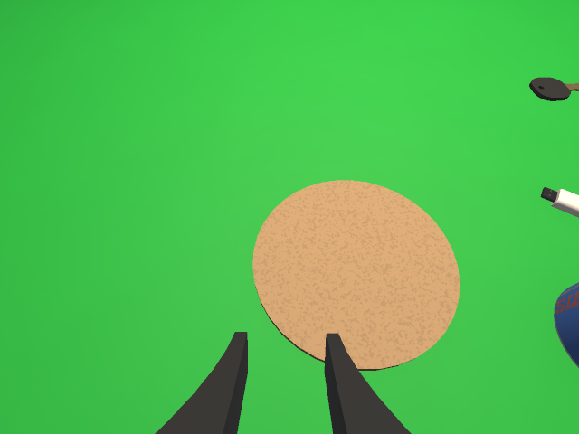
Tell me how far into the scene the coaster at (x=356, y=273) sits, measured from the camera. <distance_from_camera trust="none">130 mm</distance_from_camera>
160 mm
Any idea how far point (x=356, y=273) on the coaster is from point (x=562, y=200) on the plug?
127 mm
